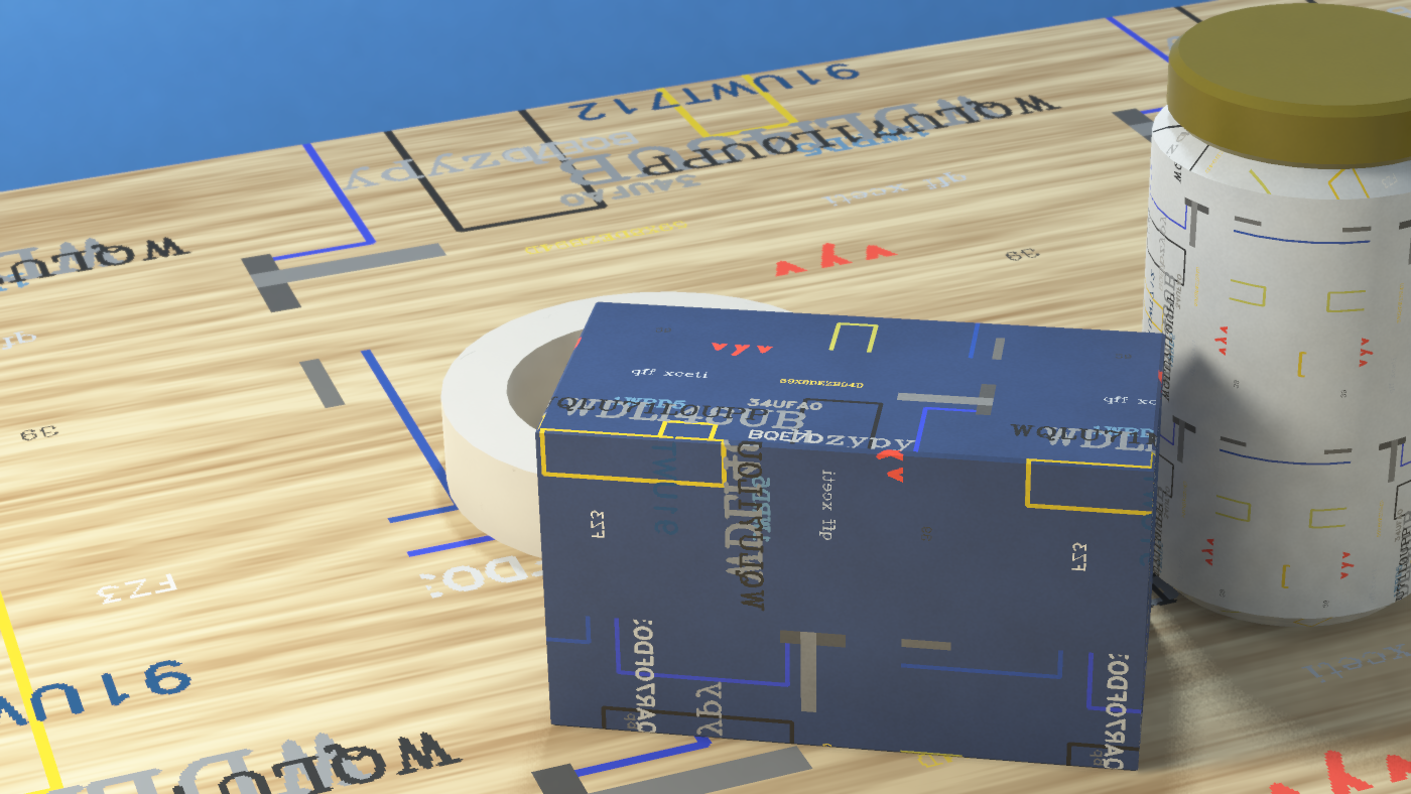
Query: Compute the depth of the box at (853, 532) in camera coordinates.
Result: Its depth is about 652 mm.
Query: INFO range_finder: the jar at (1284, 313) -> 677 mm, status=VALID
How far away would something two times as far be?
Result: Going by the figure you gave, it's 1354 mm.
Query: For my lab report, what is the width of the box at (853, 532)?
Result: 133 mm wide.
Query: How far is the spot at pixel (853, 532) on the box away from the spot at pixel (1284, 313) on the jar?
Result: It comes to 111 mm.
